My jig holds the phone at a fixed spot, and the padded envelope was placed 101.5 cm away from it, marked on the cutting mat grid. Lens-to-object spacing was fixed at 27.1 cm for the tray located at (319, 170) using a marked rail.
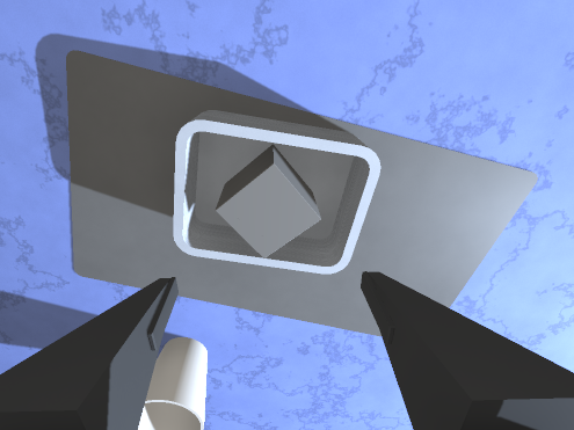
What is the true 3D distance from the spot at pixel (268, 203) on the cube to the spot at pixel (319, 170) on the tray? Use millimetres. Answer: 72
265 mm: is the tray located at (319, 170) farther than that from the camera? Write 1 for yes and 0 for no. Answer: 1
